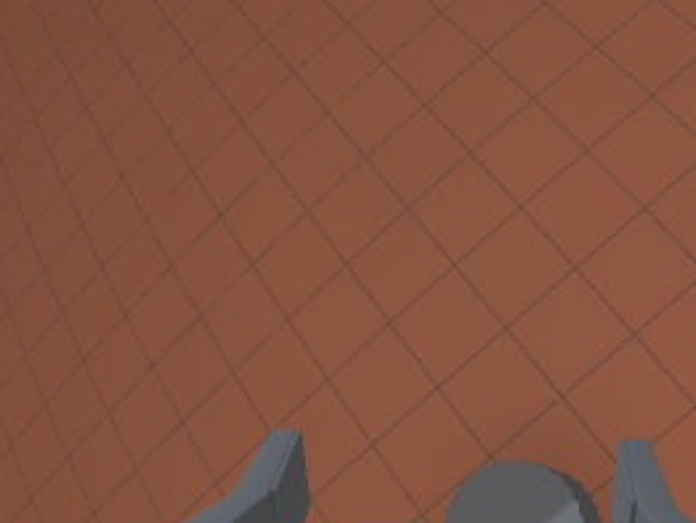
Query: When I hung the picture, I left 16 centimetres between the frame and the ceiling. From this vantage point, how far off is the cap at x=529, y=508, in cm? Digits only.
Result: 24.2
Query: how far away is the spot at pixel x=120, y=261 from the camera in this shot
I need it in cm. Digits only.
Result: 40.2
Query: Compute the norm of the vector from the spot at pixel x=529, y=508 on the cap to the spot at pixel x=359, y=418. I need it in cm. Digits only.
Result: 8.9
